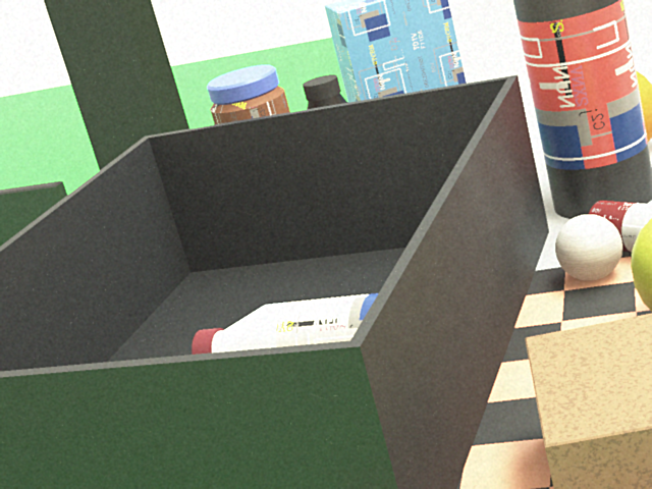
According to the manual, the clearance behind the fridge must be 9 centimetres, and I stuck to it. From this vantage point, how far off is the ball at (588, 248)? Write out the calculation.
Real size ≈ 4.1 cm
Edges: (555, 248), (621, 248)
Size in pixels = 621 - 555 = 66 px
Focal length ≈ 1220 px
Distance from the camera = focal length · real size / size in pixels = 1220 · 4.1 / 66 = 75.8 cm
